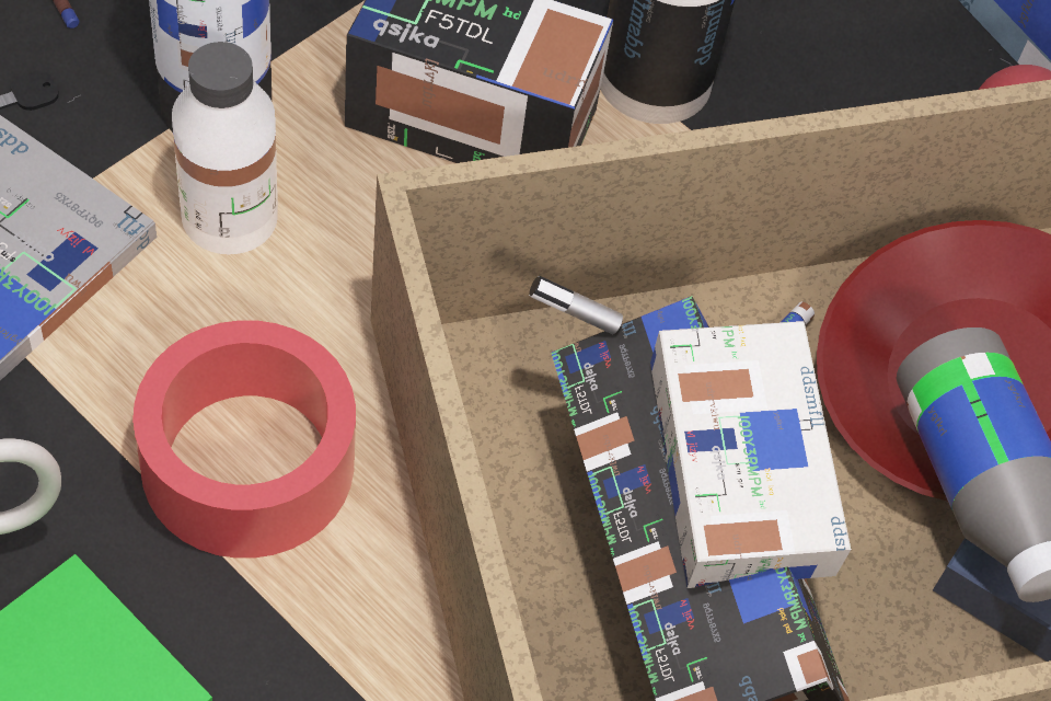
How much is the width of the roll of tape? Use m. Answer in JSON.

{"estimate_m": 0.099}

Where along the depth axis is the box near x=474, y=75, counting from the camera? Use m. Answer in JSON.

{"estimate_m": 0.977}

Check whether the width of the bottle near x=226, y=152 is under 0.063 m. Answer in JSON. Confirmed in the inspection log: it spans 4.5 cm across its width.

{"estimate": true}

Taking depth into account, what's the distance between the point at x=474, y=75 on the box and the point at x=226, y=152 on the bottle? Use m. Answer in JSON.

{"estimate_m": 0.128}

